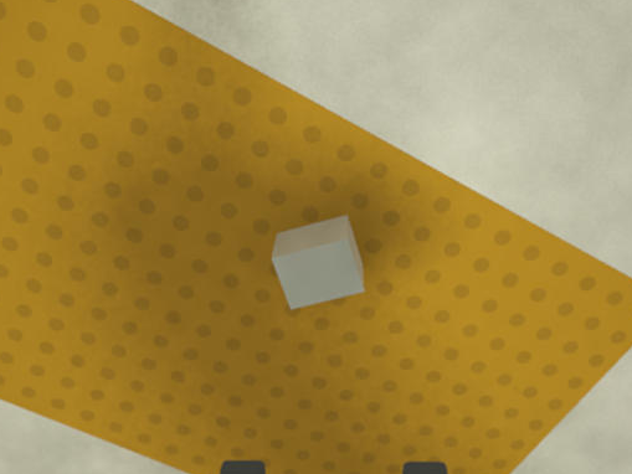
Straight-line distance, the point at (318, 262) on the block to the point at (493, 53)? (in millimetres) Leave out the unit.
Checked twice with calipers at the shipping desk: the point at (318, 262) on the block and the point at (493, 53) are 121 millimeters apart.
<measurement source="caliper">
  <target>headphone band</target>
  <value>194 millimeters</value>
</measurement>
121
